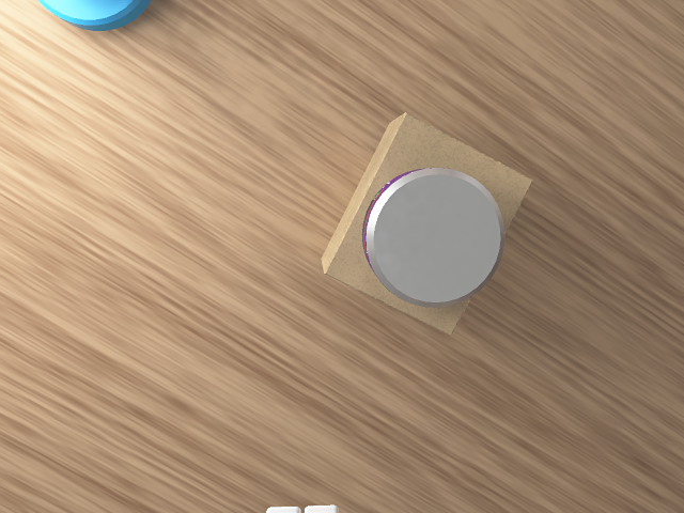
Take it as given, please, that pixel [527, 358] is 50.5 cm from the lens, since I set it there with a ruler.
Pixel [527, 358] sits 50.5 cm from the camera.
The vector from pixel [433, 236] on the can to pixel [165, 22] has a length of 25.6 cm.
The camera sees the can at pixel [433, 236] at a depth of 37.3 cm.
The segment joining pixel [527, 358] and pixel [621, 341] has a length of 7.9 cm.
